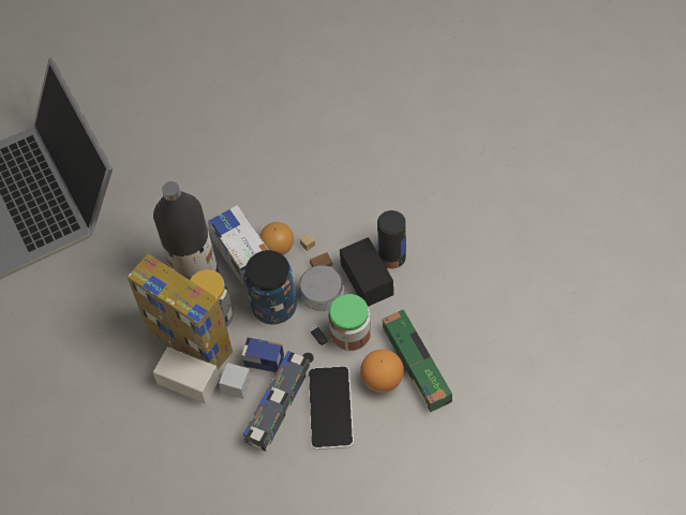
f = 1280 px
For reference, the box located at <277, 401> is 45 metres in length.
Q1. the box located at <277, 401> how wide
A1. 0.05 metres.

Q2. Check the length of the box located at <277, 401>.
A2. About 0.18 metres, going by the photo. Is 45 metres a typo?

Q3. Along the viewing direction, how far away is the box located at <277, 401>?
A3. 2.31 metres.

